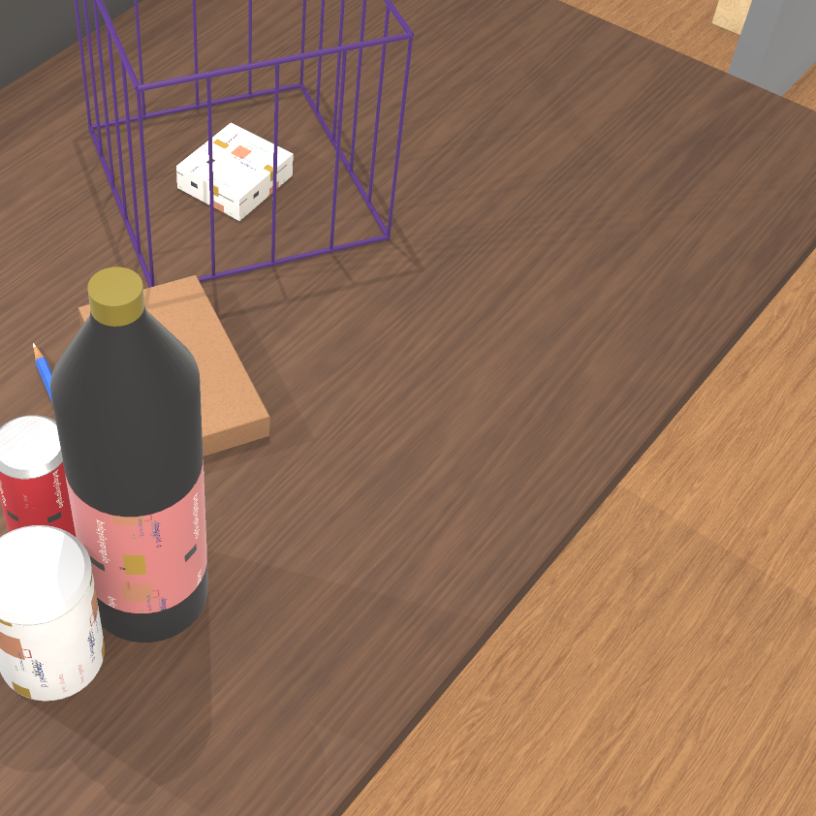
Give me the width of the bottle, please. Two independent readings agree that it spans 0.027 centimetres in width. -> 0.027 centimetres can't be right. It looks like about 8.4 centimetres.
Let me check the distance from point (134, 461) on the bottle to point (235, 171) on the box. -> 50.9 centimetres
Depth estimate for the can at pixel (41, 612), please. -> 80.5 centimetres
